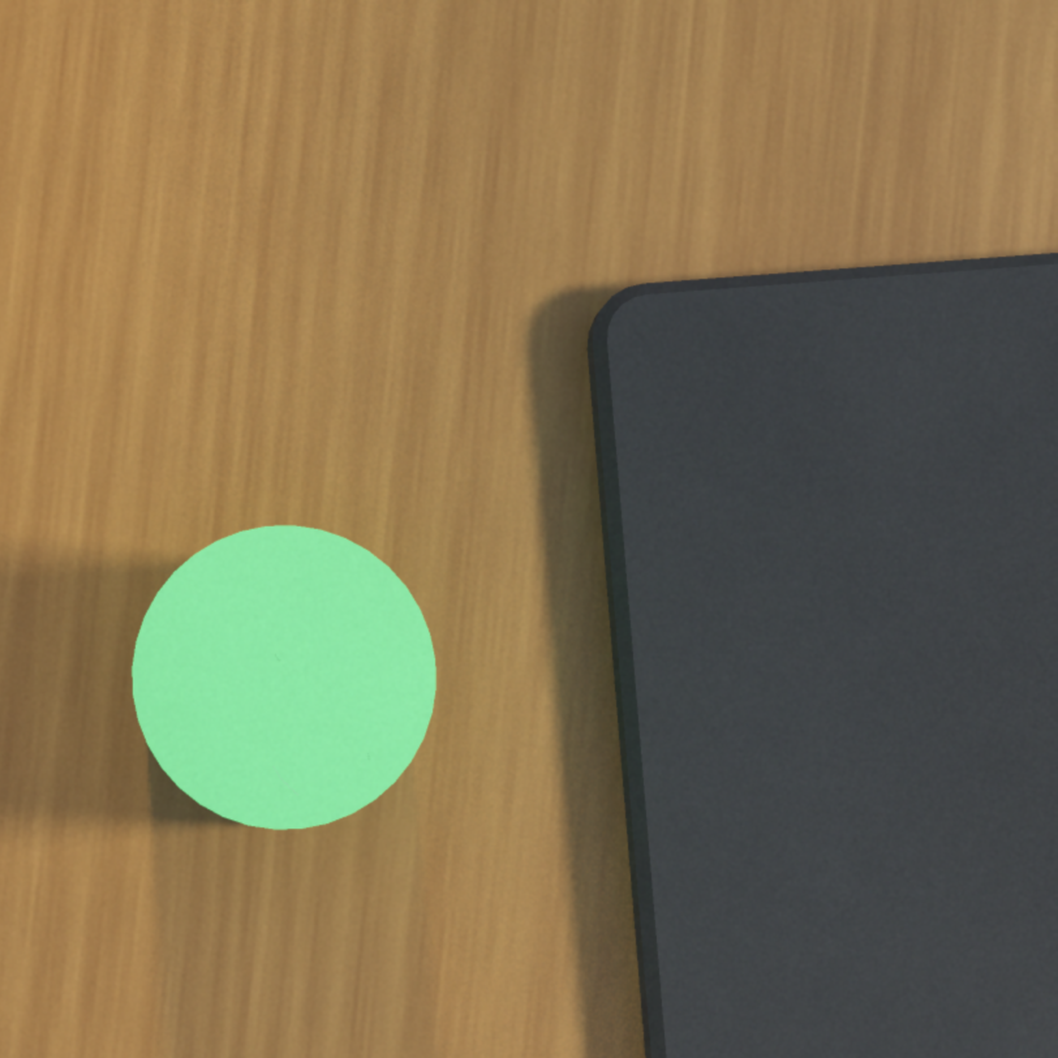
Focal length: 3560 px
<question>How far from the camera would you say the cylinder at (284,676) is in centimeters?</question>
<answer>about 47.1 cm</answer>
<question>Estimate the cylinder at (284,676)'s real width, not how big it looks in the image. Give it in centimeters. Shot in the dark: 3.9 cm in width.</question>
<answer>about 4 cm</answer>
